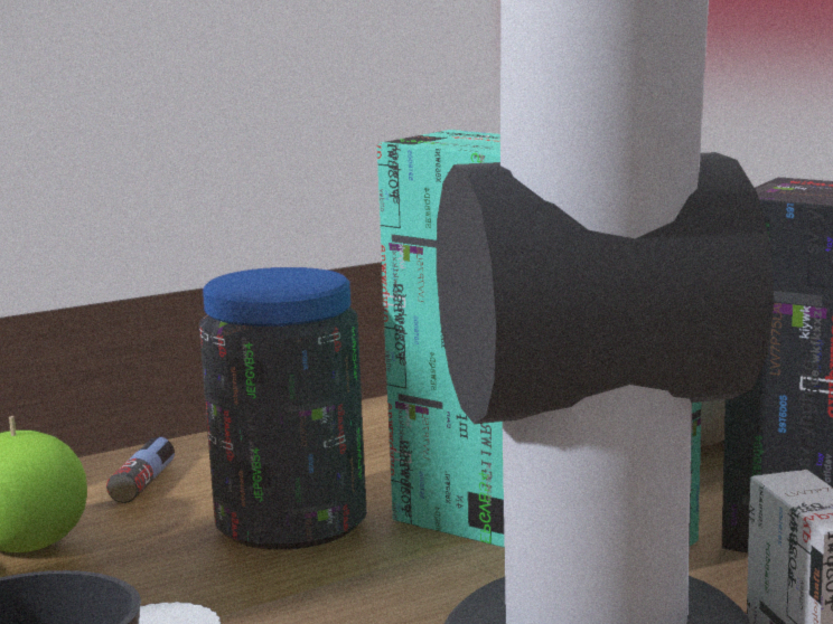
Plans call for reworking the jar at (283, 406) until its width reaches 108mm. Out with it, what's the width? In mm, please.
79mm

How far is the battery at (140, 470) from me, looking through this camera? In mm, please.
911mm

